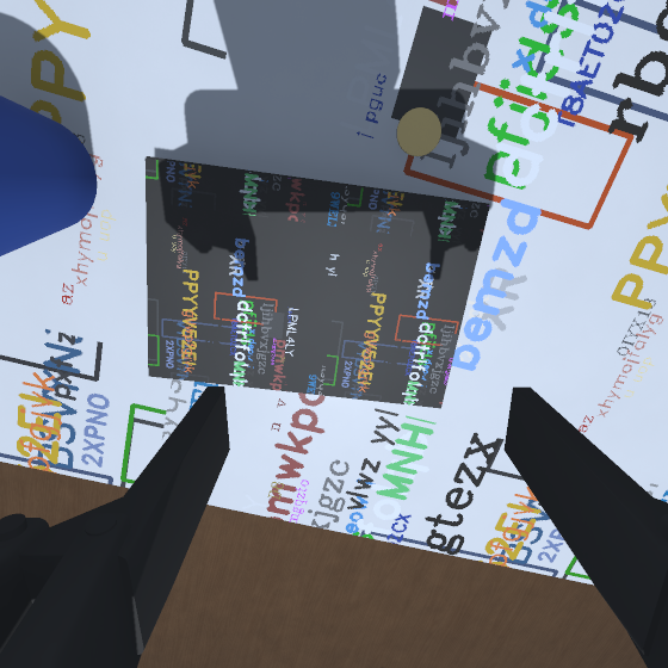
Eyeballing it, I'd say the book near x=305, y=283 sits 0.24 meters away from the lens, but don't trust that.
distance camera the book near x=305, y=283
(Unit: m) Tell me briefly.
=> 0.231 meters from the camera.
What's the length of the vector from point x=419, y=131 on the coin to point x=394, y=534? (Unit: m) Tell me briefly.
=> roughly 0.269 meters
